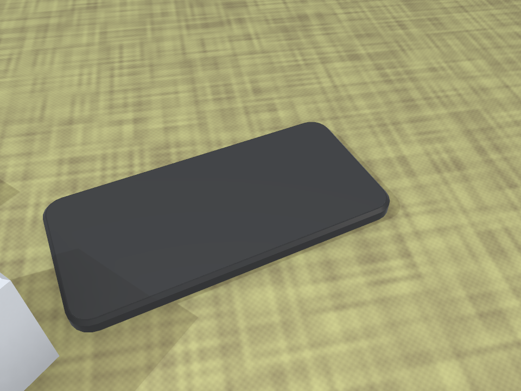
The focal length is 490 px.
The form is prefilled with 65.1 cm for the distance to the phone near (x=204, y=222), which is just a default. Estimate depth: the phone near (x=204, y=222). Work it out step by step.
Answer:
True size ≈ 14.9 cm
Edge pixels: (56, 273), (353, 156)
Size in the image = √((353 − 56)² + (273 − 156)²) = 319 px
Depth = focal length × true size / size in the image = 490 × 14.9 / 319 = 22.9 cm
